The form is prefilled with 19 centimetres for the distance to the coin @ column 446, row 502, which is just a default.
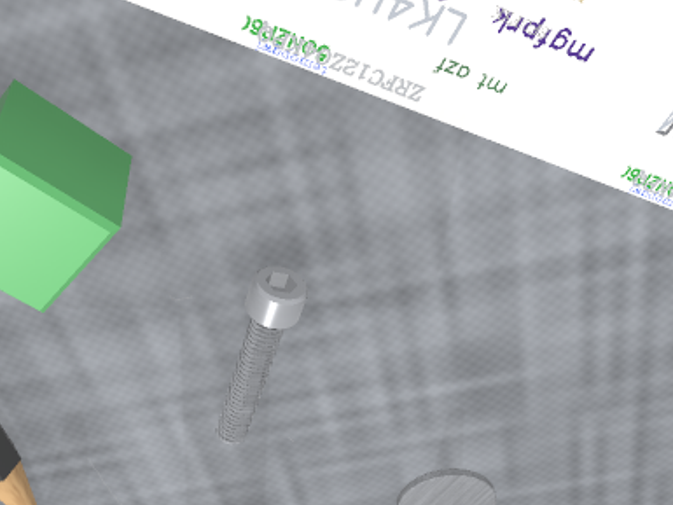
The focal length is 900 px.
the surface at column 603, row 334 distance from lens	16.5 centimetres
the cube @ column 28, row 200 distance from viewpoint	11.2 centimetres
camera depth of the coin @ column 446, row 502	18.9 centimetres
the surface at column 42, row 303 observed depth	12.3 centimetres
